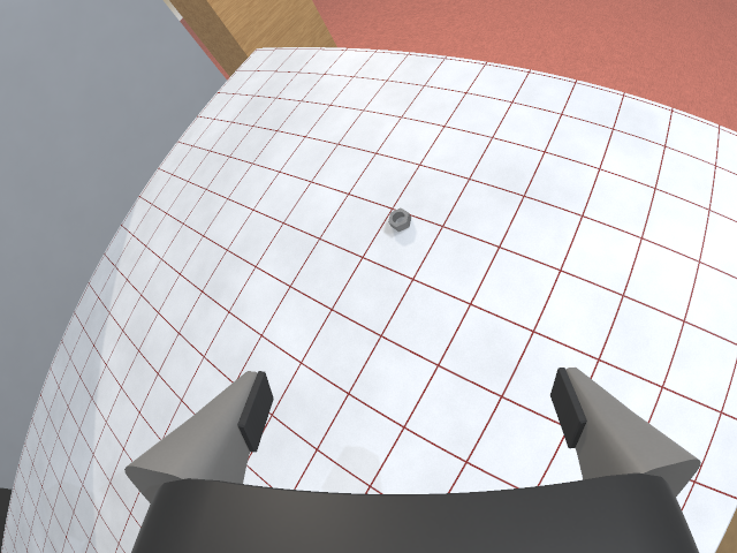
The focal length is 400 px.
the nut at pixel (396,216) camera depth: 26.6 cm.
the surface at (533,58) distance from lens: 146.7 cm.
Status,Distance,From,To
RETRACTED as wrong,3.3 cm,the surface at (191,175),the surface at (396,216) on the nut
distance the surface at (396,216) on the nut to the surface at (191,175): 24.9 cm.
